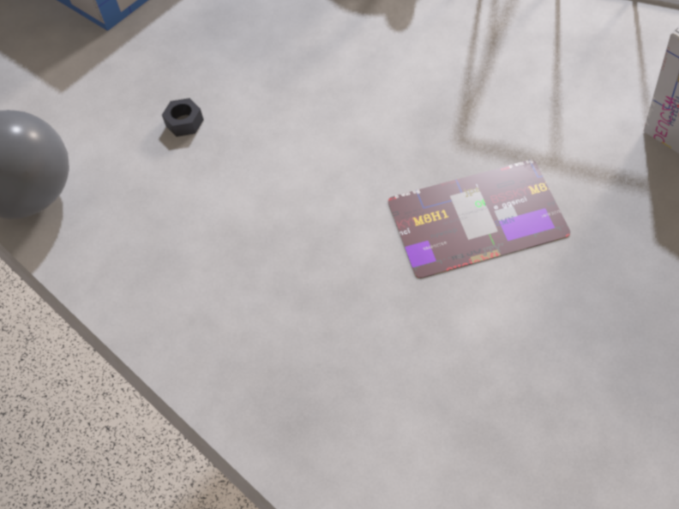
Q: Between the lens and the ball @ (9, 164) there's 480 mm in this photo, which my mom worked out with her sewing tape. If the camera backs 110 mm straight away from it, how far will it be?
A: 590 mm
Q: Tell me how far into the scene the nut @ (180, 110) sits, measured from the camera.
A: 551 mm
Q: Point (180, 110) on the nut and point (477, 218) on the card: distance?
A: 186 mm
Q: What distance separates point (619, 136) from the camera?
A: 520 mm
